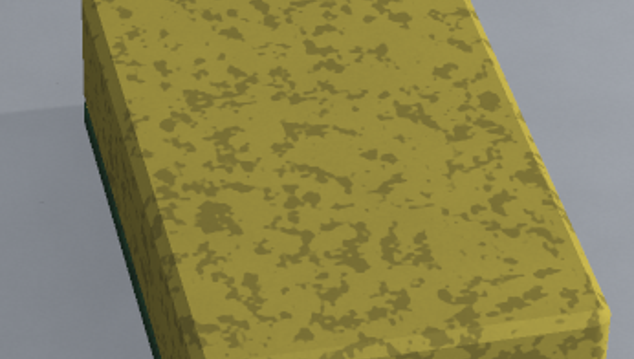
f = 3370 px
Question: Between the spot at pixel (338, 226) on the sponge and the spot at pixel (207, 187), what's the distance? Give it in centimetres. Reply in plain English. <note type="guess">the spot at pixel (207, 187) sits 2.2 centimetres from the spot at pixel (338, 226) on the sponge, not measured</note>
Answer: The distance from the spot at pixel (338, 226) on the sponge to the spot at pixel (207, 187) is 2.5 centimetres.

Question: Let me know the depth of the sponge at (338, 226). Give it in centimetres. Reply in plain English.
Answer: The camera is separated from the sponge at (338, 226) by 59.5 centimetres.

